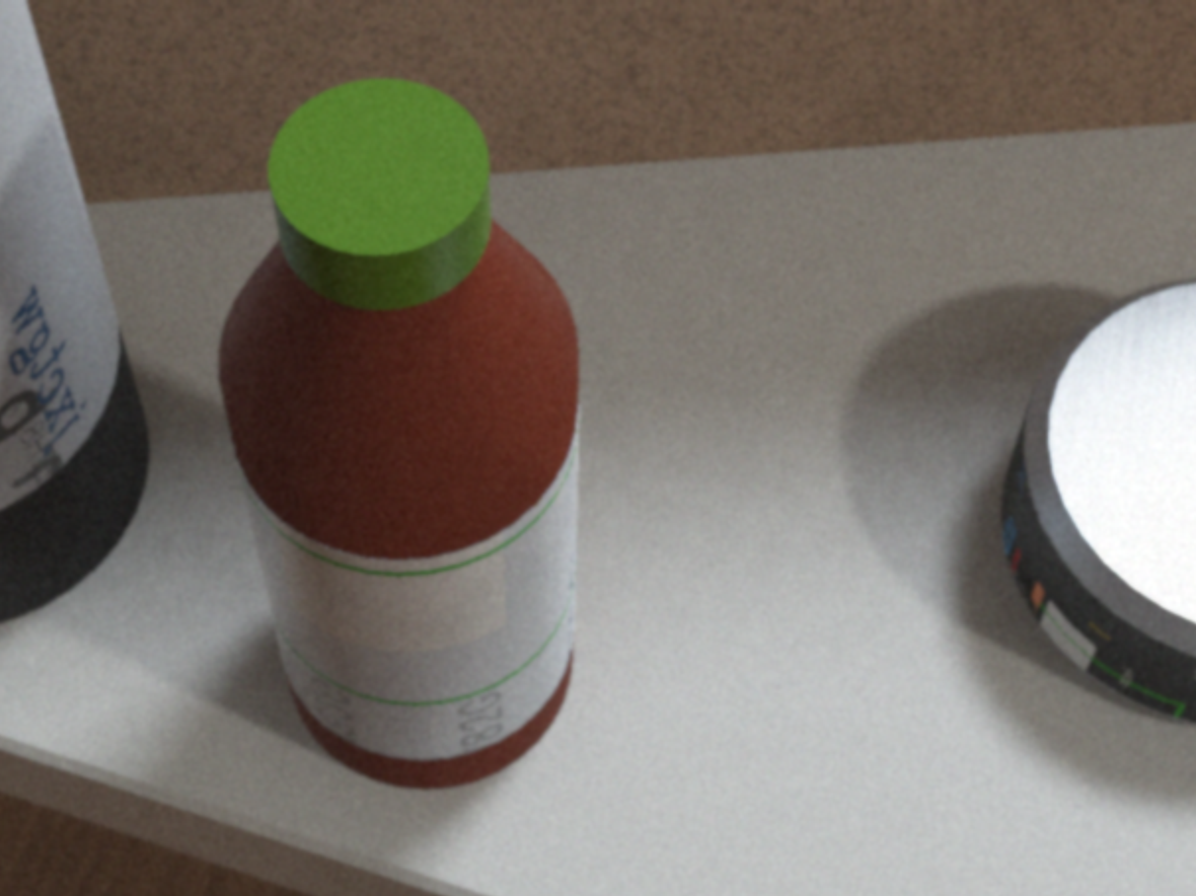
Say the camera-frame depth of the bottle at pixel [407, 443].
Roughly 13.2 inches.
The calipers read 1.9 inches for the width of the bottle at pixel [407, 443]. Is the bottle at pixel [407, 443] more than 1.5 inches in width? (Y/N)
Y.
